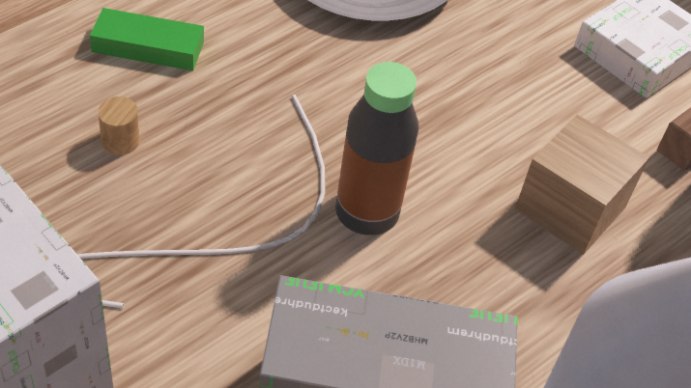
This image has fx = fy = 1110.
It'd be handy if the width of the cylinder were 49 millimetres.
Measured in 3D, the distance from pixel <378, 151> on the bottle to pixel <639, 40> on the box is 279 millimetres.
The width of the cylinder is 26 millimetres.
